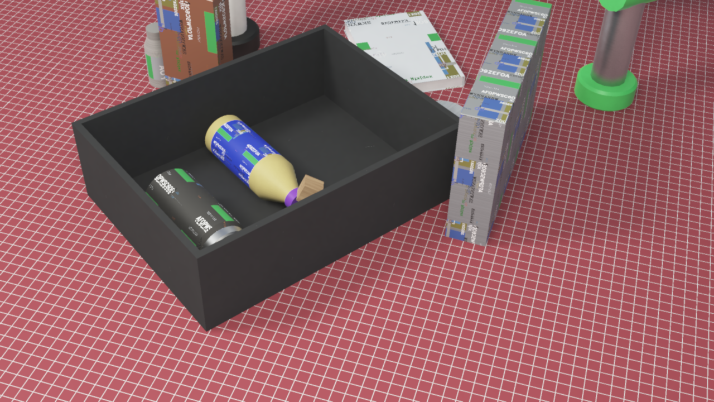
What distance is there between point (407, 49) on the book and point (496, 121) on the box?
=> 46.8 centimetres.
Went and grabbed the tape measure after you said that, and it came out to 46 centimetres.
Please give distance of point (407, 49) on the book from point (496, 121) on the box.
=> 46 centimetres.
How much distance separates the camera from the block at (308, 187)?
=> 112.2 centimetres.
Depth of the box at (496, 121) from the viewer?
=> 103 centimetres.
